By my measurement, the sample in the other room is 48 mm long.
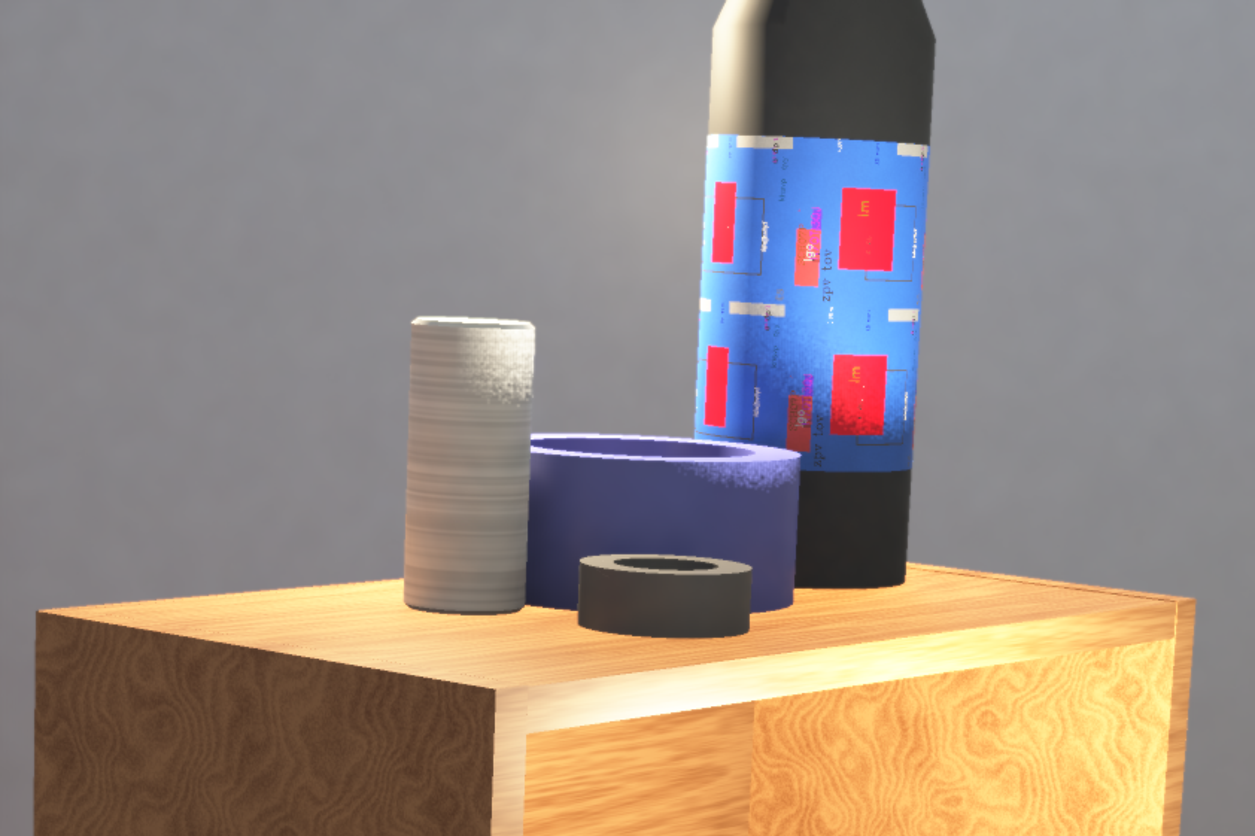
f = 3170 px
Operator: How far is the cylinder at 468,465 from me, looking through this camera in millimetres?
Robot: approximately 953 mm
